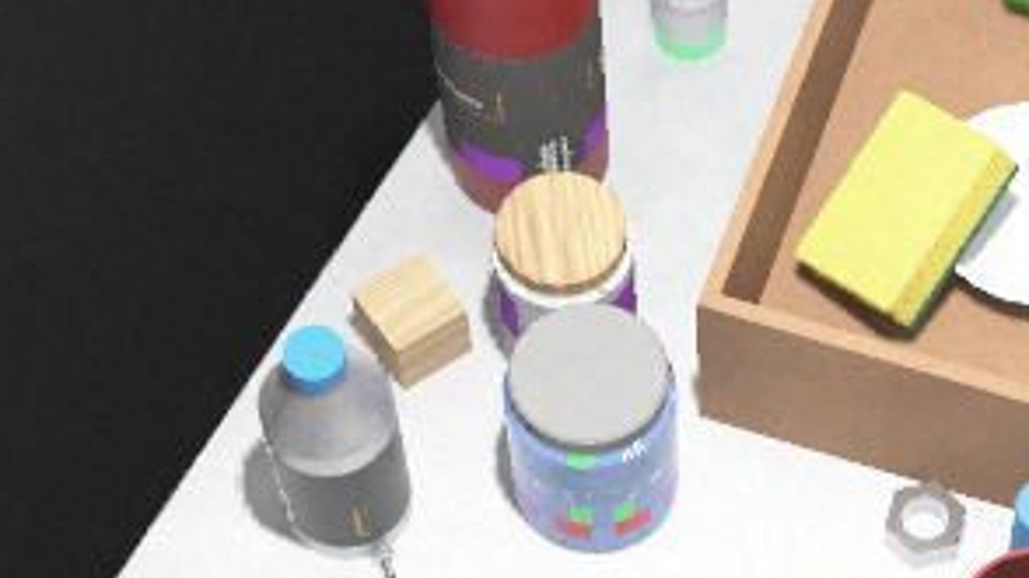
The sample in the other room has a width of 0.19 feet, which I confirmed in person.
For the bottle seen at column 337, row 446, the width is 0.2 feet.
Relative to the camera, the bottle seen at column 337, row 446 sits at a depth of 5.1 feet.
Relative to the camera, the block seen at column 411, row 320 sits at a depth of 5.5 feet.
